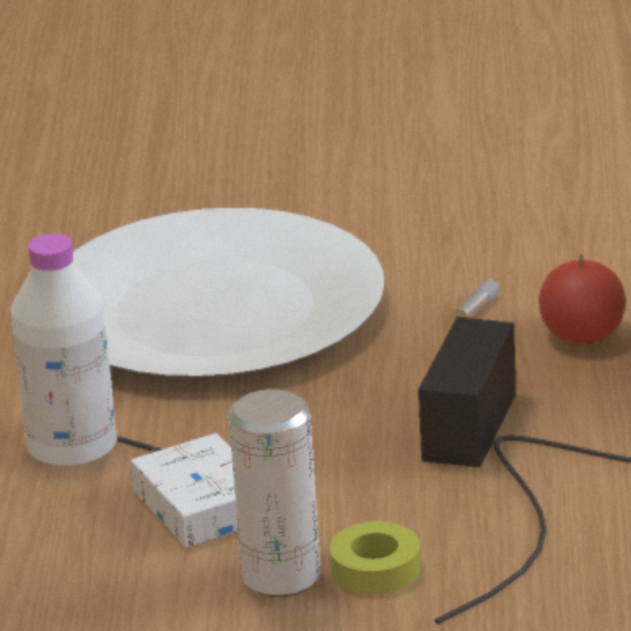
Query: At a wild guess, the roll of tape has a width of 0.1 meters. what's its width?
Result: About 0.06 meters.
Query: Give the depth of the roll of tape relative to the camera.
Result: About 2.39 meters.
